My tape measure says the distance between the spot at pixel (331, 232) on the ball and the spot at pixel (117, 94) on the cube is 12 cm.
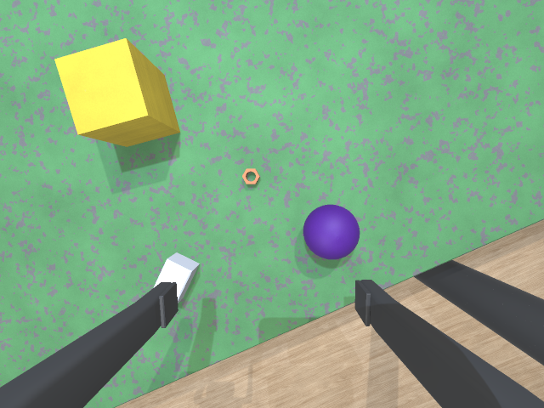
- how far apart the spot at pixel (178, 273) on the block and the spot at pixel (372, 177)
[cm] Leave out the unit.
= 13
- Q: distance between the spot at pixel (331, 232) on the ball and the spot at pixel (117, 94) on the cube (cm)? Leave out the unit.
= 12
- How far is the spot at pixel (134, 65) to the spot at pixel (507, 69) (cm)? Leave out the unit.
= 20.2
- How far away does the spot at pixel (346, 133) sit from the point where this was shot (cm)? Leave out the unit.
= 13.9
